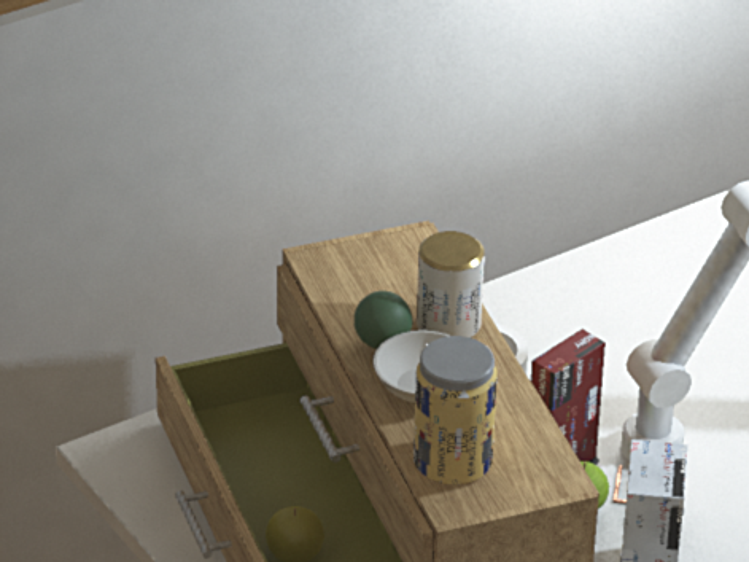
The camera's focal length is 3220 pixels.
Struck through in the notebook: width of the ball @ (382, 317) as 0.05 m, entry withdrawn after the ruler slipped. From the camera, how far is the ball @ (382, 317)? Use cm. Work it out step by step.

Actual size ≈ 6.4 cm
Opposite edges: (355, 330), (406, 304)
Size in the image = sqrt((406 - 355)^2 + (330 - 304)^2) = 57 px
Distance from the camera = focal length * actual size / size in the image = 3220 * 6.4 / 57 = 361.5 cm
